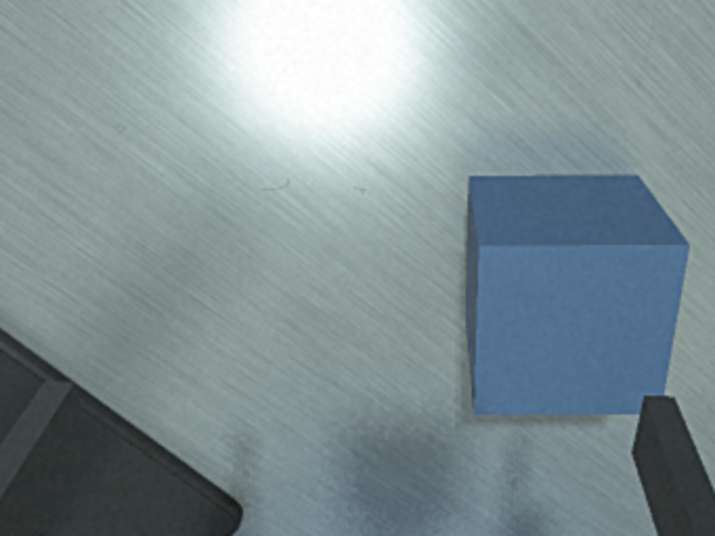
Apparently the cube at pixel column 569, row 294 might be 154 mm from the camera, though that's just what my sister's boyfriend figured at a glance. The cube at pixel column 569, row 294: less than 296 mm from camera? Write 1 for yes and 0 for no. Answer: 1
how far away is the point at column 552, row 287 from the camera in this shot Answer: 194 mm.
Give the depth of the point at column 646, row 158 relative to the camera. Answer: 231 mm.
